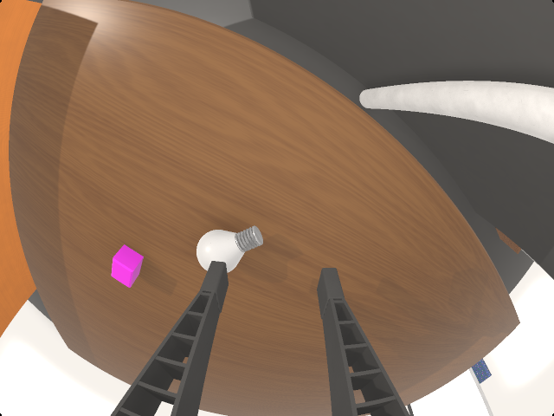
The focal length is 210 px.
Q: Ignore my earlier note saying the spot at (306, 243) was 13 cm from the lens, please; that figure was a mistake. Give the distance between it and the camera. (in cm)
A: 16.1 cm
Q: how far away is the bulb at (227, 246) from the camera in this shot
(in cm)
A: 13.2 cm
